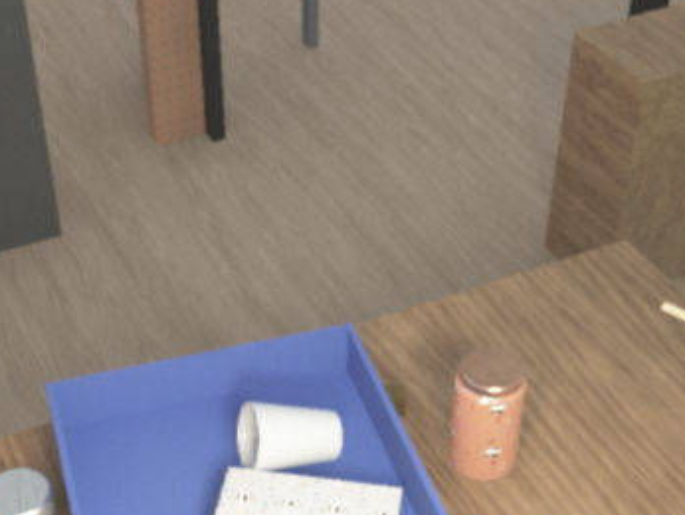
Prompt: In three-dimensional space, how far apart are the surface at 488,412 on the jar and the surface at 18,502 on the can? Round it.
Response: Approximately 56 cm.

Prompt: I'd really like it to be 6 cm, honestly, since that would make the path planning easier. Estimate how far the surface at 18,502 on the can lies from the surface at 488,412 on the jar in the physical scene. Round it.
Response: About 56 cm, straight-line.

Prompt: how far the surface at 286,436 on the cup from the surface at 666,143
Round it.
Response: Estimated: 158 cm.

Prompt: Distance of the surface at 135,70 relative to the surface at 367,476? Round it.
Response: They're about 253 cm apart.

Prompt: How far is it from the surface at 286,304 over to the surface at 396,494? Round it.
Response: Straight line: 157 cm.

